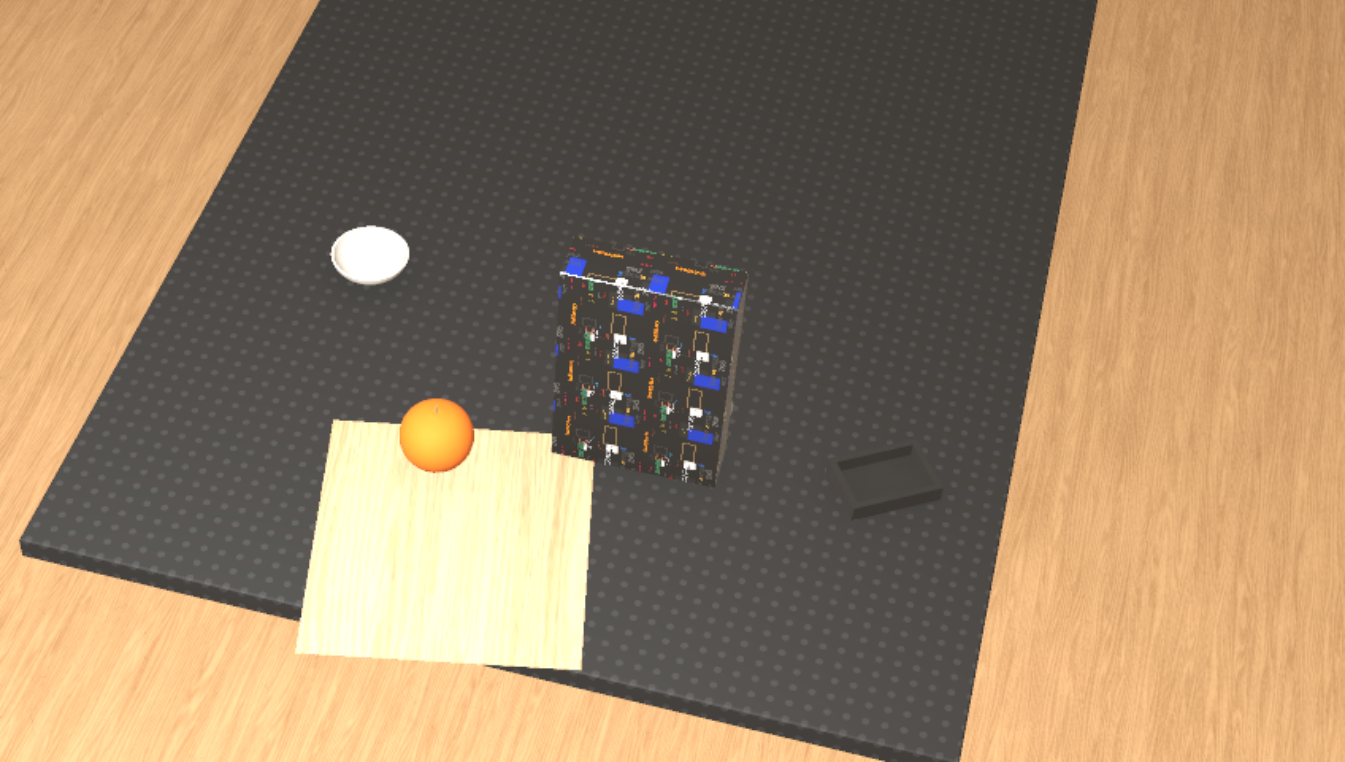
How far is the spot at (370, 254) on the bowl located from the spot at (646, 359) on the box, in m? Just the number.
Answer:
0.47
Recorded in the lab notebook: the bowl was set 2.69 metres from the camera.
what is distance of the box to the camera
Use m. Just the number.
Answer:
2.37
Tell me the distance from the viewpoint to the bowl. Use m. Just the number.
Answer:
2.69
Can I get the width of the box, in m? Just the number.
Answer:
0.19
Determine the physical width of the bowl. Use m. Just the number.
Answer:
0.09
